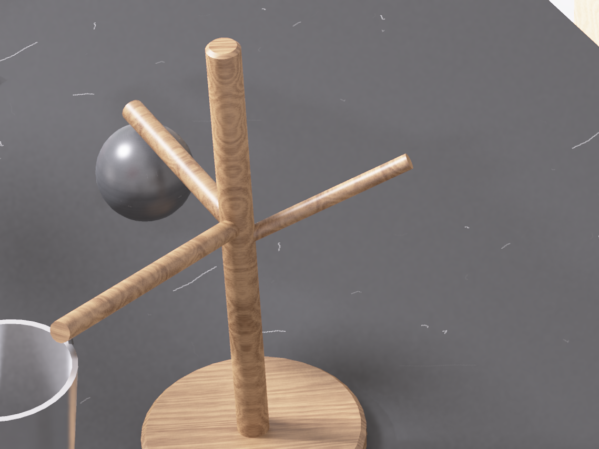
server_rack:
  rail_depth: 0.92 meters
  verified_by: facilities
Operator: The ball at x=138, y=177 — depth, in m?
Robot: The ball at x=138, y=177 sits 1.6 meters from the camera.
